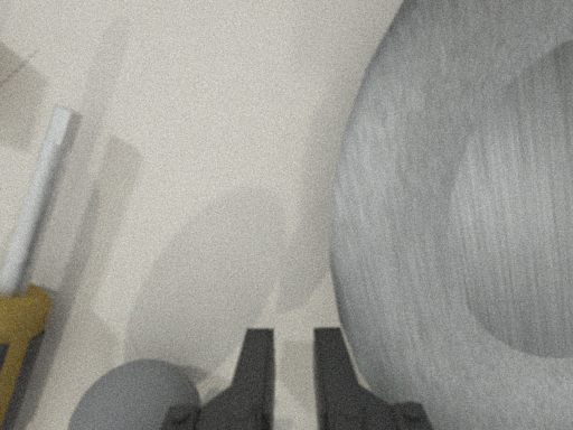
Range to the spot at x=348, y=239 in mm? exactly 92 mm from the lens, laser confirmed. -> 92
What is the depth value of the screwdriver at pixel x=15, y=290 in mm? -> 83
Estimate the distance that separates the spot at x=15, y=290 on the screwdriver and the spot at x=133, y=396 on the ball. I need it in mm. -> 37
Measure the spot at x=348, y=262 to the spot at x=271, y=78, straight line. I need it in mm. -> 53
